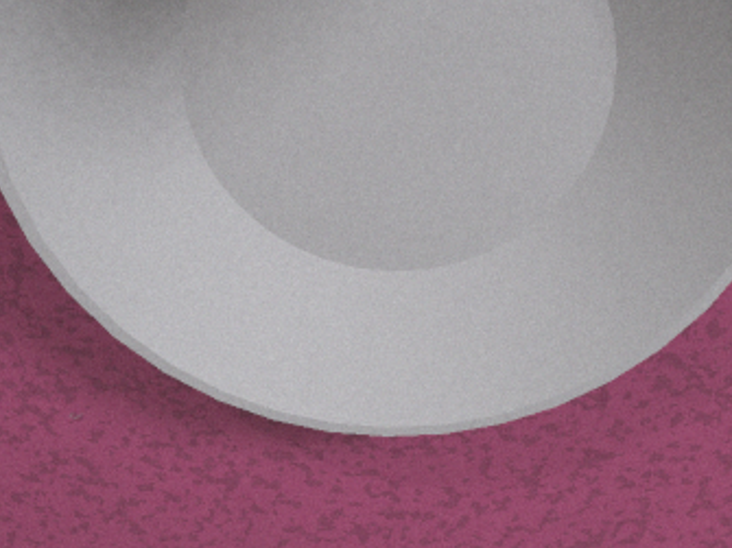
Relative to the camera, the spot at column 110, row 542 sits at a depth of 28.5 cm.
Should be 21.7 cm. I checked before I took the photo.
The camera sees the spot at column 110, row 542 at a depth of 21.7 cm.
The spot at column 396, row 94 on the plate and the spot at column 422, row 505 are 9.9 cm apart.
